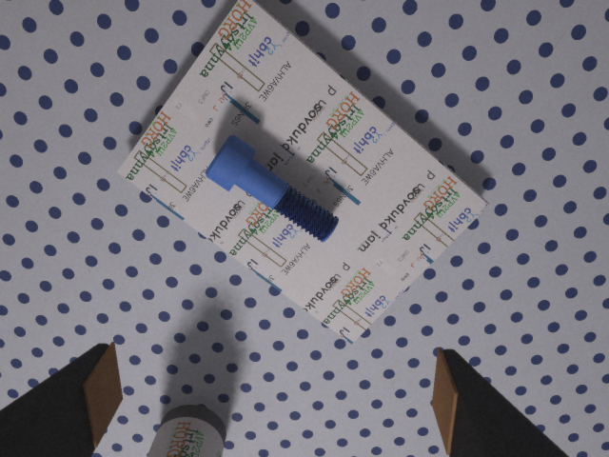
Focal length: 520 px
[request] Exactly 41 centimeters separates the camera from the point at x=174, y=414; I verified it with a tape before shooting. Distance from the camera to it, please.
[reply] 41 centimeters
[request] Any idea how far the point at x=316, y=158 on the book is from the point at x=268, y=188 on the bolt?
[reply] 4 centimeters
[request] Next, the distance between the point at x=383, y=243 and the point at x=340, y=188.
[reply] 4.9 centimeters
